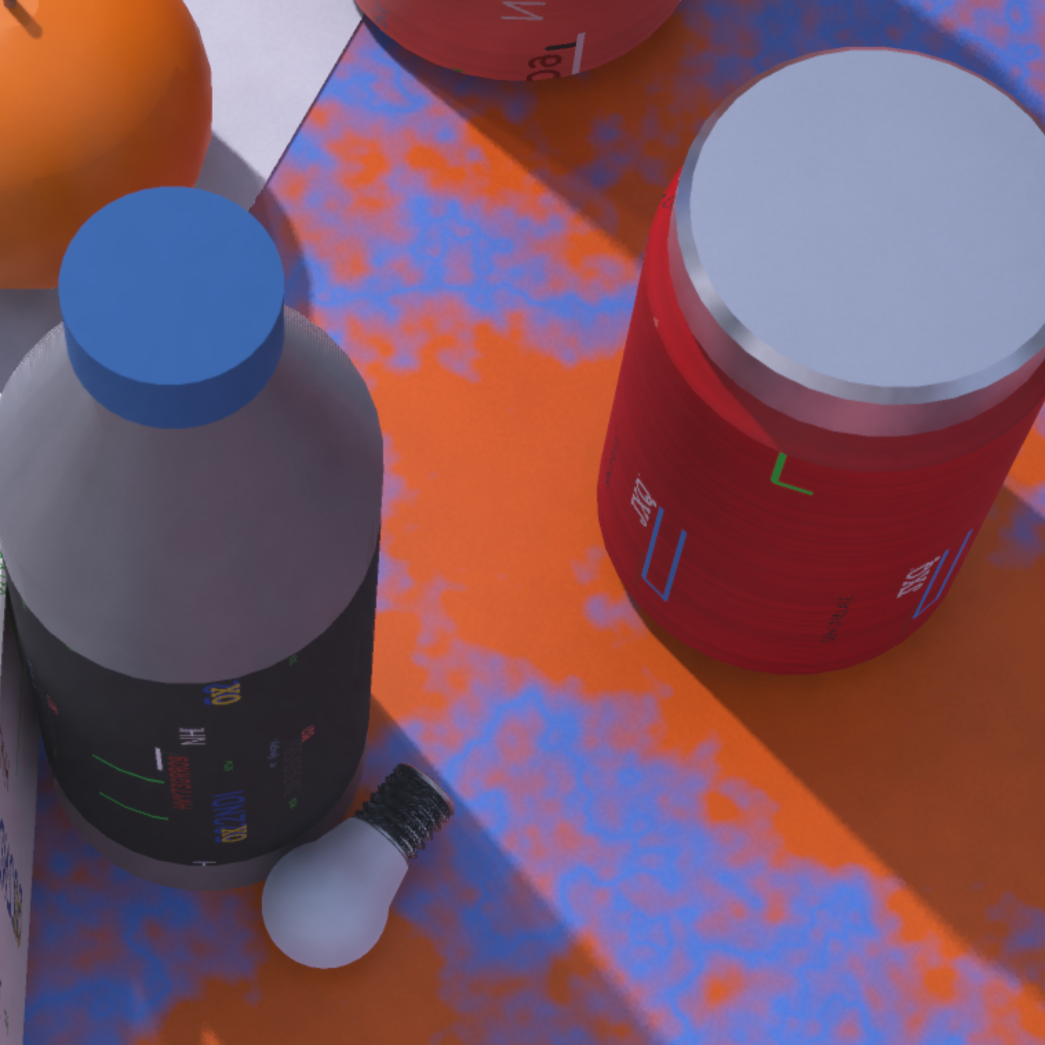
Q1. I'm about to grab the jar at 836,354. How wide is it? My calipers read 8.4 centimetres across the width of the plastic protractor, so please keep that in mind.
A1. About 6.8 centimetres

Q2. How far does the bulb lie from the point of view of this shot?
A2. About 52.5 centimetres

